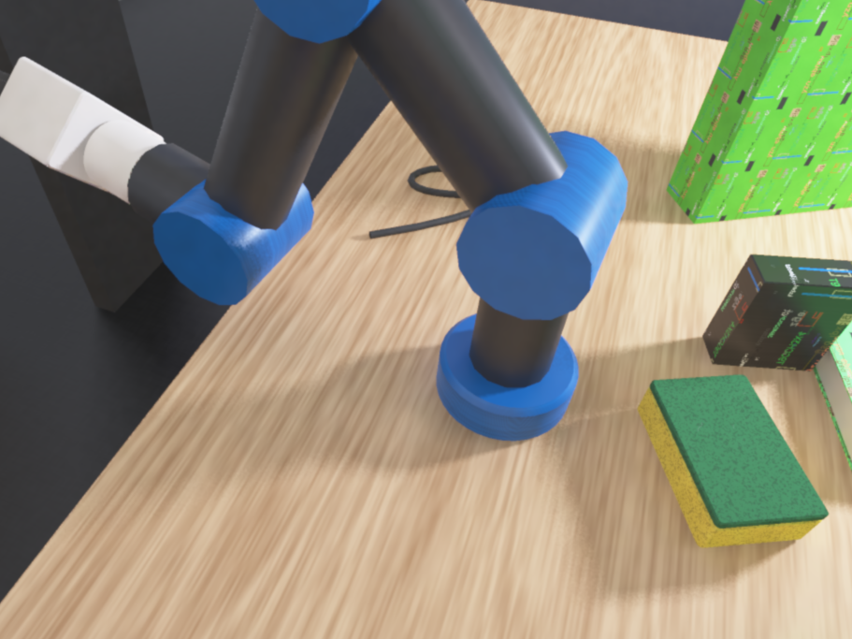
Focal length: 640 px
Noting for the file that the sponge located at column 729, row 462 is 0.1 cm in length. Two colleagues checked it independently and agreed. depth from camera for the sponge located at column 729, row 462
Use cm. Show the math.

0.1 cm can't be right, so I'll go by the picture.
True span: about 10.4 cm
Endpoints: (696, 377), (768, 542)
Span in pixels = sqrt((768 - 696)^2 + (542 - 377)^2) = 180 px
Depth = focal length * true span / span in pixels = 640 * 10.4 / 180 = 37.0 cm
